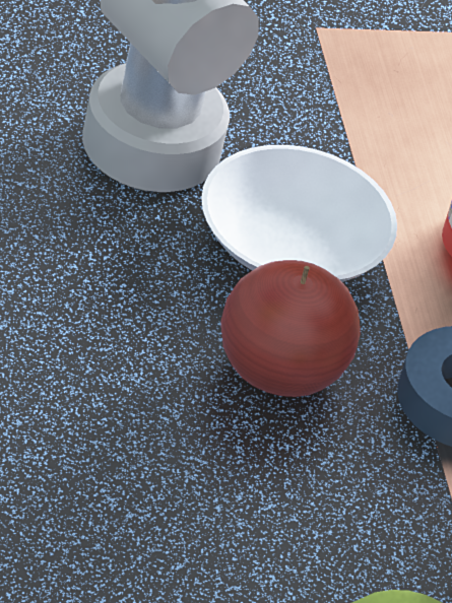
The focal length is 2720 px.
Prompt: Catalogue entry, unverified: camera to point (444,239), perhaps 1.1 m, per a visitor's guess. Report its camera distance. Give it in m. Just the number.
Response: 1.47

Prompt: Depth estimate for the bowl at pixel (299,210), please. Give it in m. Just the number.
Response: 1.46

